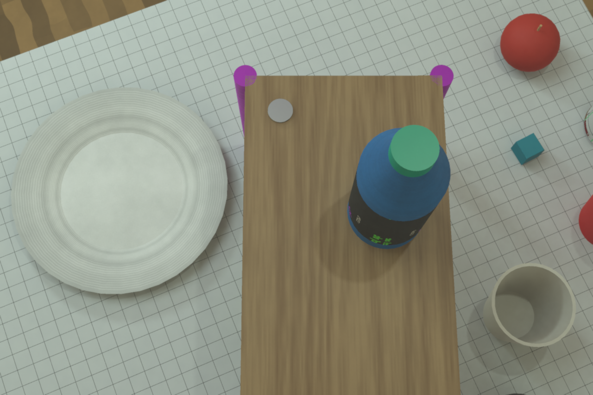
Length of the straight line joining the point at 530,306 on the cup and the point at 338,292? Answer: Close to 0.282 m.
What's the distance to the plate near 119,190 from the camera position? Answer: Close to 0.827 m.
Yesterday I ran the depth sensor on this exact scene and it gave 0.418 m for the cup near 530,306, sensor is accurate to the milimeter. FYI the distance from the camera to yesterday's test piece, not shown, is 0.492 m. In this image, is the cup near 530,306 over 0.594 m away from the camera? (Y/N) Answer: N
